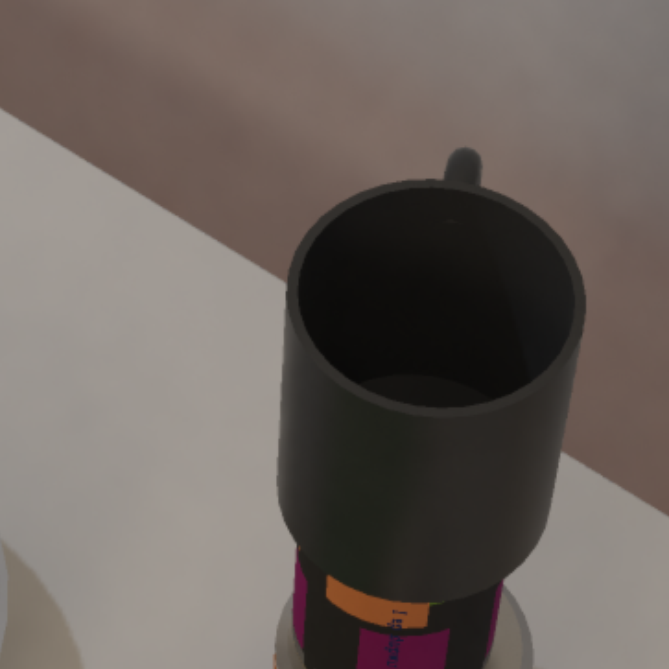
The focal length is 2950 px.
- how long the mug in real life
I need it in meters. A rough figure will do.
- Approx. 0.12 m.
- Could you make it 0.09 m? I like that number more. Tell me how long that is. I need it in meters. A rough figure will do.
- Approx. 0.12 m.
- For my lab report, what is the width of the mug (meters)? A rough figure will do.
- Approx. 0.08 m.
